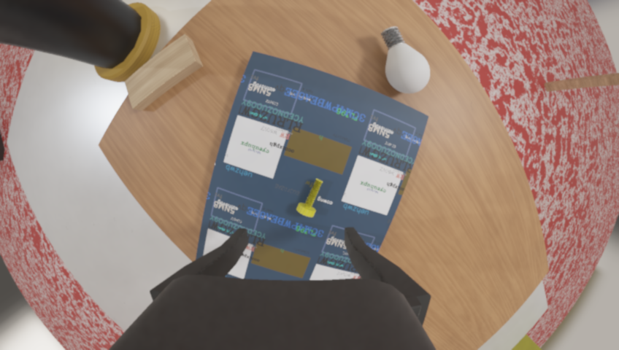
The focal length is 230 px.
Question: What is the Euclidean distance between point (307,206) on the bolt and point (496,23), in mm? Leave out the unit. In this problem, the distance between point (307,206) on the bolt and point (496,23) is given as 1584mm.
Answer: 1584

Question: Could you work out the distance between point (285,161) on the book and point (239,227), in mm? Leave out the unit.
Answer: 69

